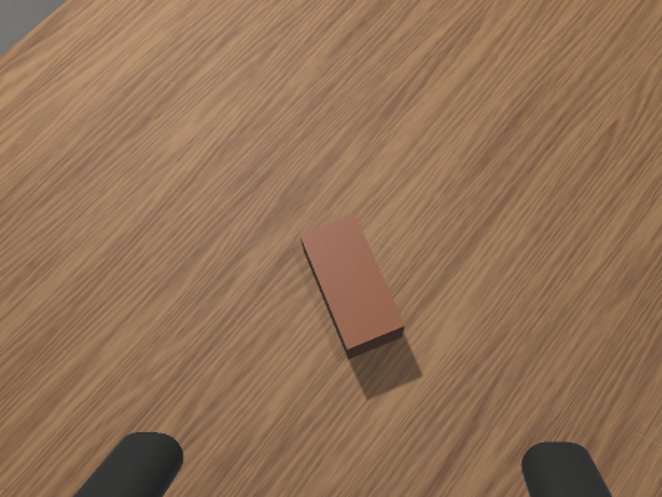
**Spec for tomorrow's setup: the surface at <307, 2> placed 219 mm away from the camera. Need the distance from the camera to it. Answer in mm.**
around 421 mm

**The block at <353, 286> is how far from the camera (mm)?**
around 325 mm

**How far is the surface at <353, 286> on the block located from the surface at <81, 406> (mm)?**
around 151 mm

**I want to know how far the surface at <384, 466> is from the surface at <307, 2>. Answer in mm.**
around 288 mm

